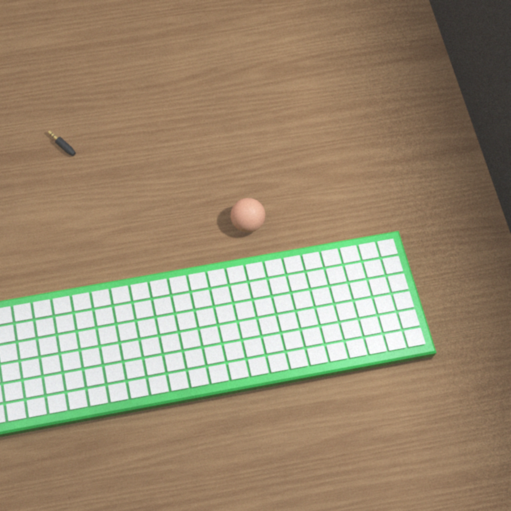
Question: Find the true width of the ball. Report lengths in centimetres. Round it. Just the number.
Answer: 3

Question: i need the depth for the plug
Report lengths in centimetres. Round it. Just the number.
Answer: 108

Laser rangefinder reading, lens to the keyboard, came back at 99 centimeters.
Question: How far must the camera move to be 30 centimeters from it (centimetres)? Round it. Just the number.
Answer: 69

